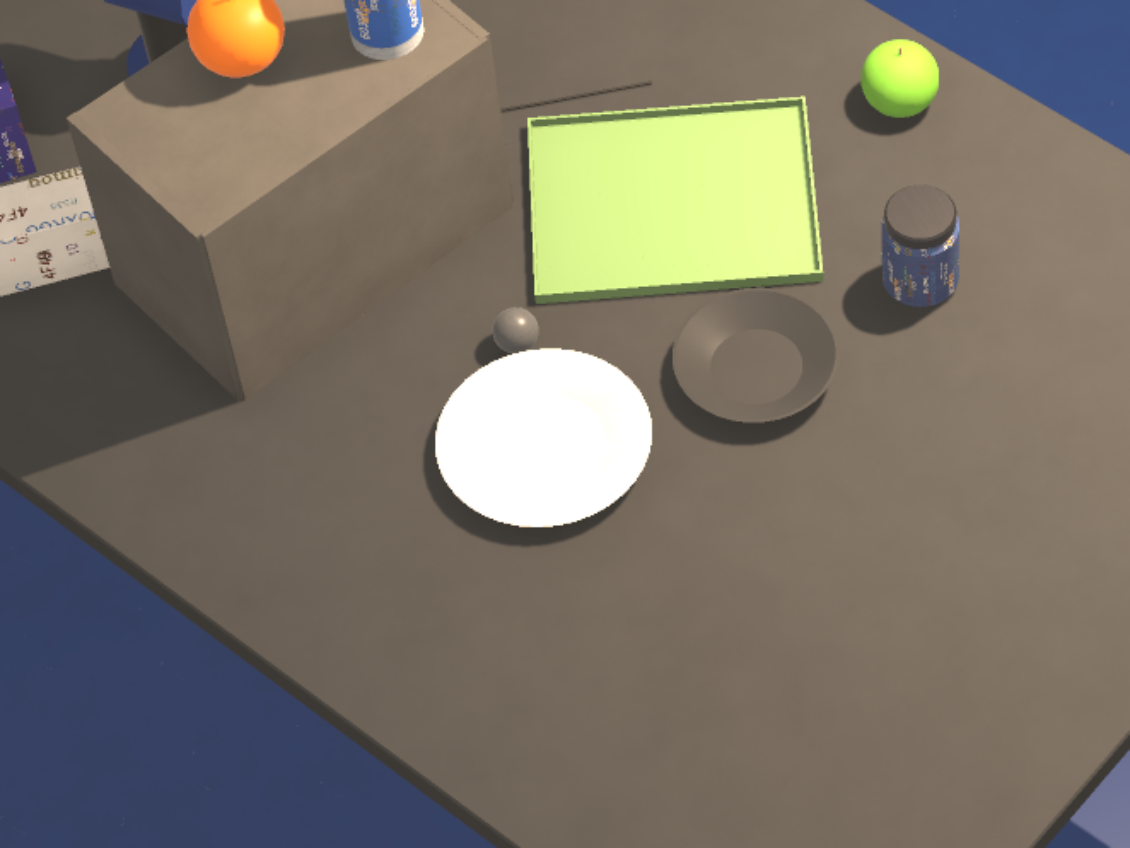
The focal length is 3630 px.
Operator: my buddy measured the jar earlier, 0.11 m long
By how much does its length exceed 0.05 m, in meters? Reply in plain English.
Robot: It works out to 0.06 m.
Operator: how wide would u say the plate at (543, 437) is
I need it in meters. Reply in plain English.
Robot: Measured across, the plate at (543, 437) comes to 0.19 m.
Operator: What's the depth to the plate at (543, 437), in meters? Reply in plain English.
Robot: The camera sees the plate at (543, 437) at a depth of 3.14 m.
